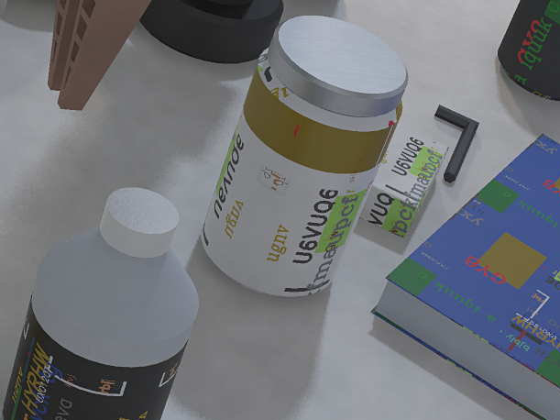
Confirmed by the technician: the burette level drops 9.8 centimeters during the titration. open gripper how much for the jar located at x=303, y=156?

Approximately 7.7 centimeters.

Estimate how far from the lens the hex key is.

102.4 centimeters, roughly.

